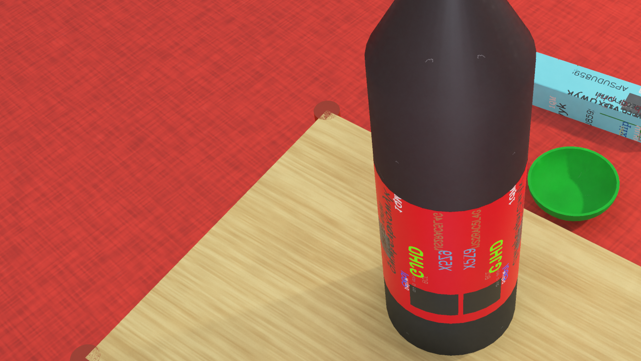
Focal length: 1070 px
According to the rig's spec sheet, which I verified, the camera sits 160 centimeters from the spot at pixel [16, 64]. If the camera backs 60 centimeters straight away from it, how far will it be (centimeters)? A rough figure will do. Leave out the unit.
220
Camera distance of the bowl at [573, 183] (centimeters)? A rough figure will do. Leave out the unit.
135
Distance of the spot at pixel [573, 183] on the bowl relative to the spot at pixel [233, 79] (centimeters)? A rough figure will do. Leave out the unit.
50
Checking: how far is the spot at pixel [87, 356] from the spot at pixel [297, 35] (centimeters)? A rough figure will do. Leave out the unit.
83
